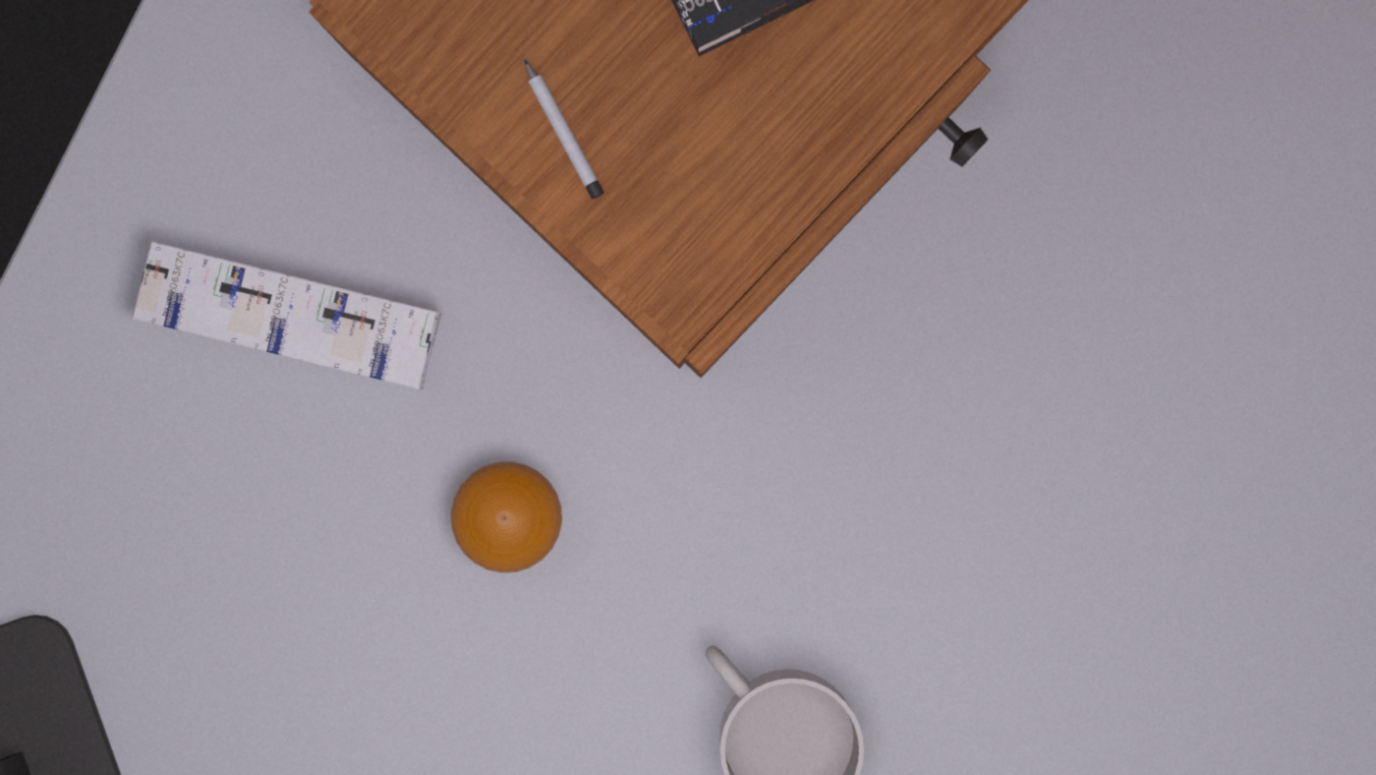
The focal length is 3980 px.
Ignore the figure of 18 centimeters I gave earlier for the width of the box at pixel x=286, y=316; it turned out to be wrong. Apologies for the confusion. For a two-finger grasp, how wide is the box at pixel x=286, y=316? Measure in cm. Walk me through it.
Depth ≈ 258.4 cm
Edge pixels: (277, 354), (296, 278)
Size in the image = √((296 - 277)² + (354 - 278)²) = 78 px
Real size = depth · size in the image / focal length = 258.4 · 78 / 3980 = 5.1 cm
